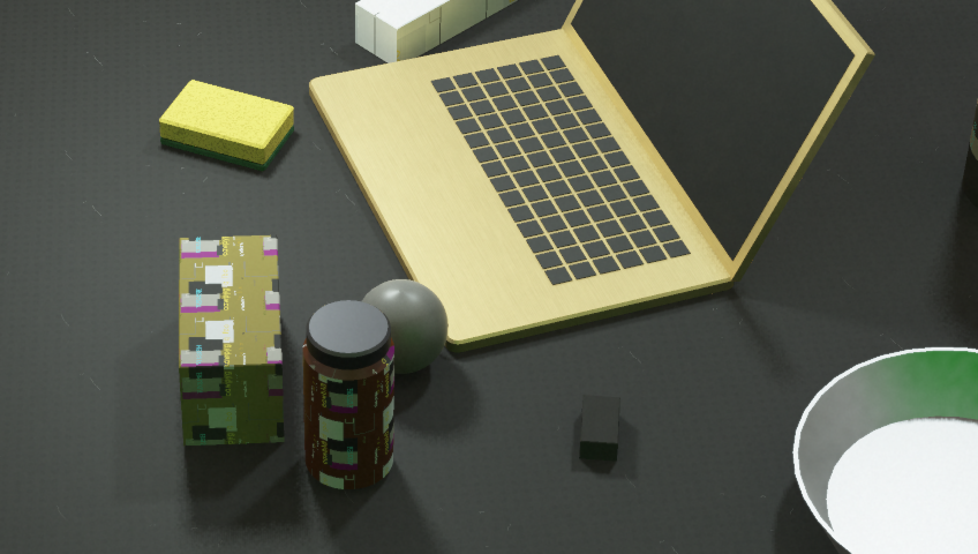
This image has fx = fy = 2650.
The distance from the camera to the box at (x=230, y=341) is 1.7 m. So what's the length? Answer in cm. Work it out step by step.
Distance from the camera ≈ 170.0 cm (given)
Edge pixels: (226, 237), (232, 444)
Apparent size = √((232 − 226)² + (444 − 237)²) = 207 px
Real size = distance from the camera × apparent size ÷ focal length = 170.0 × 207 ÷ 2650 = 13.3 cm
